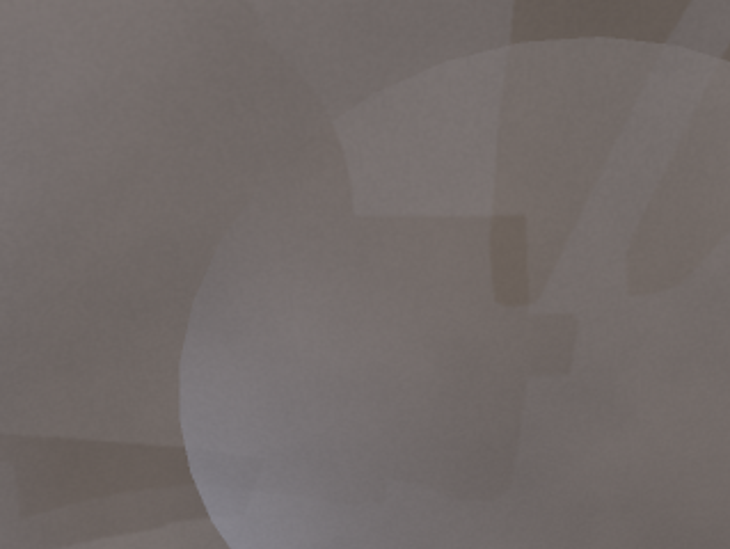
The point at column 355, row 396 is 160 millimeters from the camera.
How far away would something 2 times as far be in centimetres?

32 cm

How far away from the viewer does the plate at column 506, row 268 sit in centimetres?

15 cm

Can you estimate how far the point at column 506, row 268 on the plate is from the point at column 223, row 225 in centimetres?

4.4 cm

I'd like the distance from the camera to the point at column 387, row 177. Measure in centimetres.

14.4 cm

